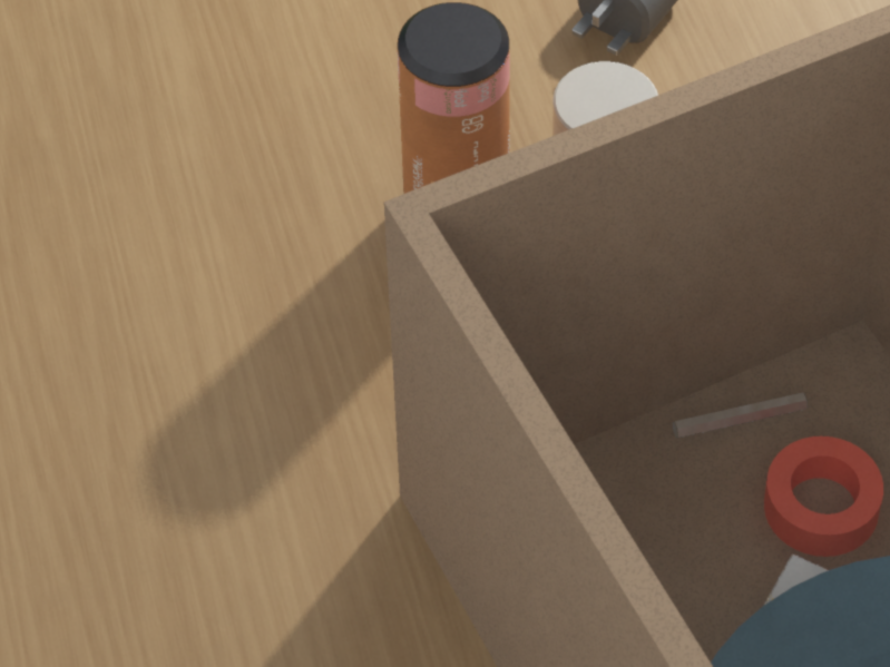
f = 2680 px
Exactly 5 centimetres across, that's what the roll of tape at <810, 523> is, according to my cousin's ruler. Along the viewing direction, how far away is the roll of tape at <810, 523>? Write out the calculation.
Real span ≈ 5.0 cm, as given
Edge pixels: (766, 485), (880, 507)
Apparent span = √((880 − 766)² + (507 − 485)²) = 116 px
Depth = focal length × real span ÷ apparent span = 2680 × 5.0 ÷ 116 = 115.5 cm
